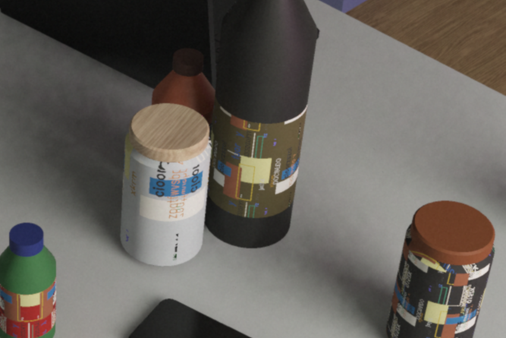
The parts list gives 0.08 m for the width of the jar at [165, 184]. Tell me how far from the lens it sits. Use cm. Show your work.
Physical size = 8.0 cm (your figure)
Edge pixels: (122, 180), (206, 188)
Apparent size = sqrt((206 - 122)^2 + (188 - 180)^2) = 84 px
Focal length: about 1390 px
Depth = focal length * physical size / apparent size = 1390 * 8.0 / 84 = 132.4 cm
